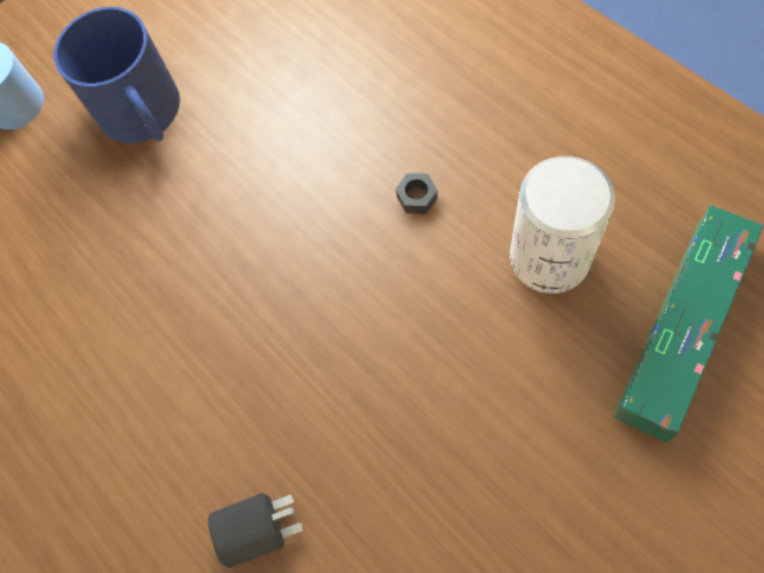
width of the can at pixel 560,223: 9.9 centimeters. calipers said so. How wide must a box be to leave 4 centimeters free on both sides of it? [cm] 17.9 centimeters
